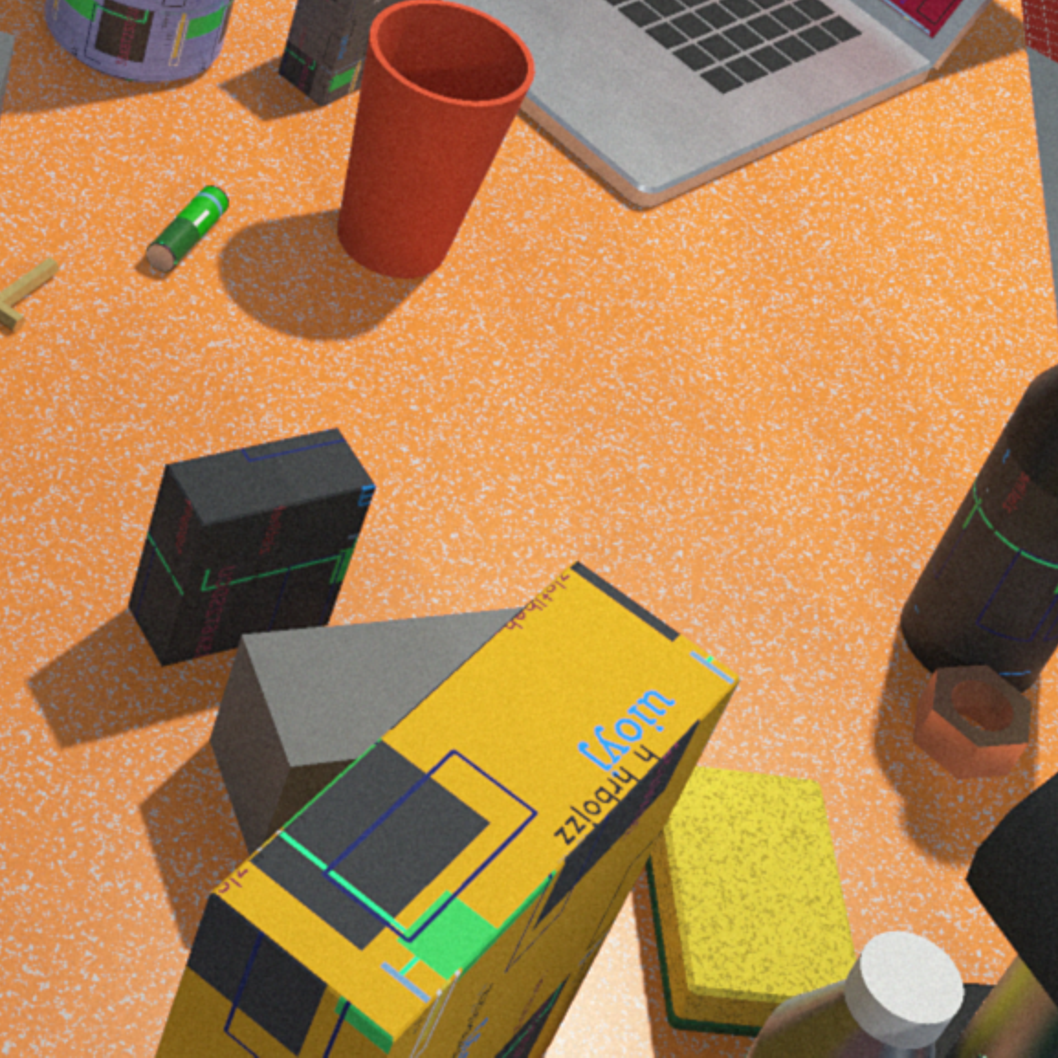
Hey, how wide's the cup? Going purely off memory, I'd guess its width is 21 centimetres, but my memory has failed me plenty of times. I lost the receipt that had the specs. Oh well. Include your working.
Distance ≈ 111.7 cm
Edges: (357, 106), (487, 171)
Size in the image = √((487 - 357)² + (171 - 106)²) = 145 px
Focal length ≈ 2680 px
Real size = distance × size in the image / focal length = 111.7 × 145 / 2680 = 6.0 cm
